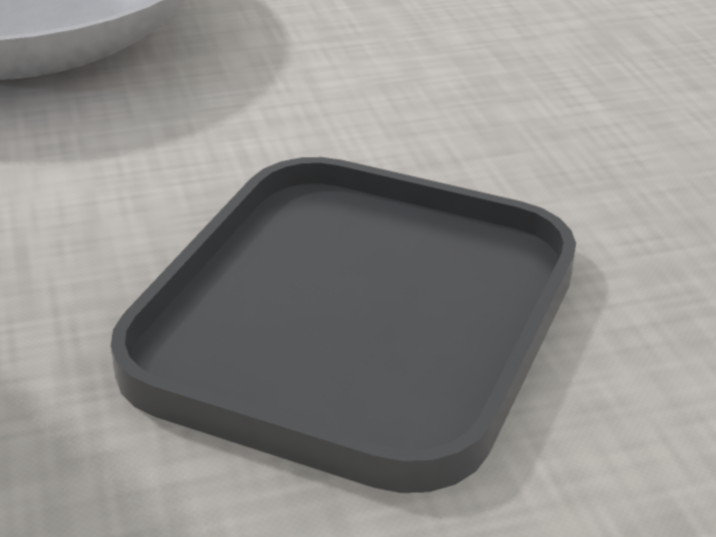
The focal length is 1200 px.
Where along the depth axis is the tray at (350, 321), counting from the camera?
34.8 cm
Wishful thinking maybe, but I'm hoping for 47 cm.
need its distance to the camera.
34.8 cm
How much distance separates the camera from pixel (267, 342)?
34 cm
